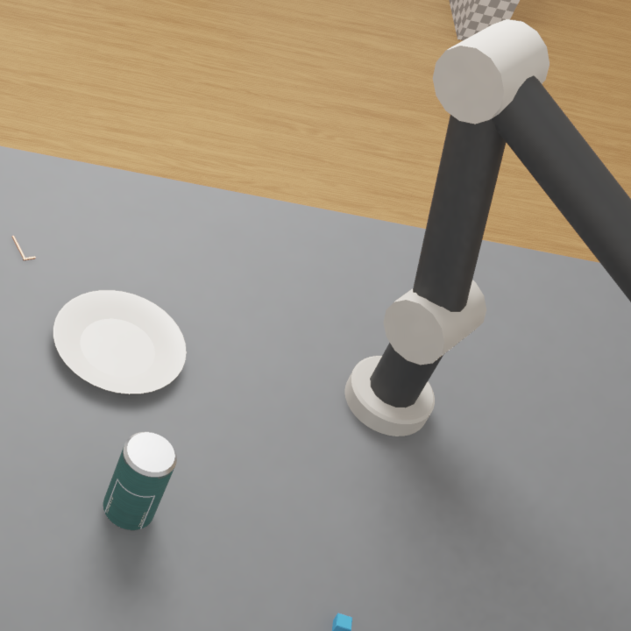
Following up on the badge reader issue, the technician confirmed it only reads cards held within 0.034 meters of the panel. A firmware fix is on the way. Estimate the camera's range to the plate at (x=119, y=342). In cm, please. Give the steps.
Real size ~ 18.4 cm
Edge pixels: (54, 325), (185, 358)
Size in the image = sqrt((185 - 54)**2 + (358 - 325)**2) = 135 px
Focal length ~ 1420 px
Distance = focal length * real size / size in the image = 1420 * 18.4 / 135 = 193.5 cm
